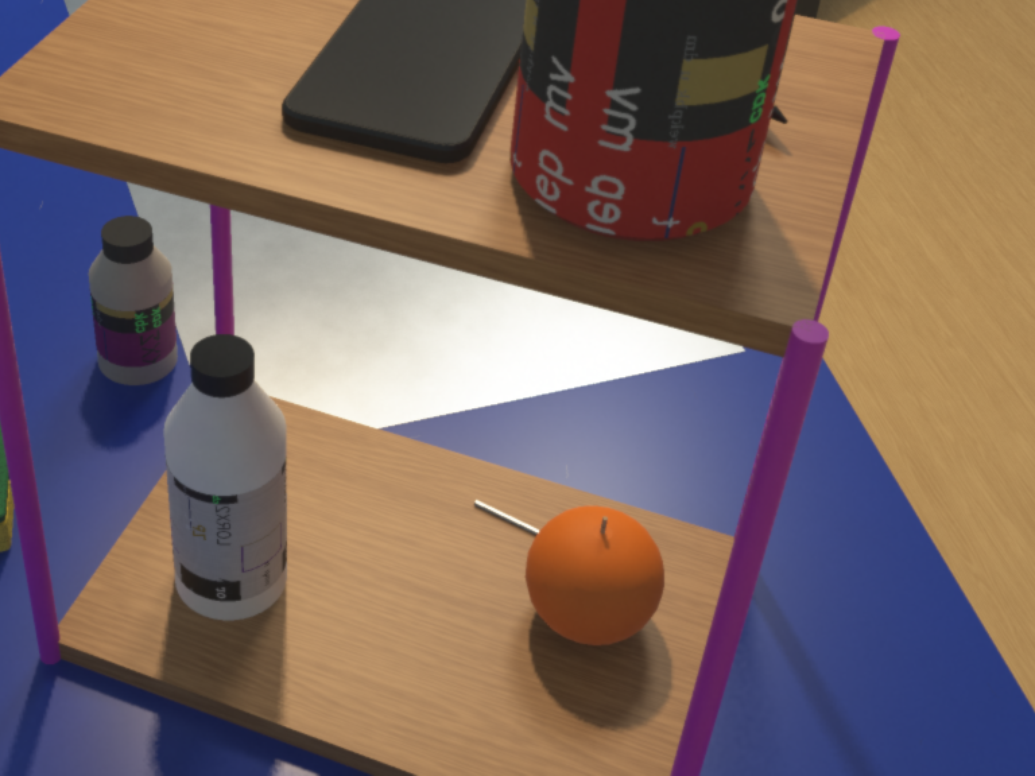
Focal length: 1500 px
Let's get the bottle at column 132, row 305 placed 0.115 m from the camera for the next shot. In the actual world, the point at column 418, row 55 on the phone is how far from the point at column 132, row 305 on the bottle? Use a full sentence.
From the point at column 418, row 55 on the phone to the point at column 132, row 305 on the bottle it is 0.355 m.
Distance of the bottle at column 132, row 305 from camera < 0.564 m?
no
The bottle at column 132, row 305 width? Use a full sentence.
Measured across, the bottle at column 132, row 305 comes to 0.048 m.
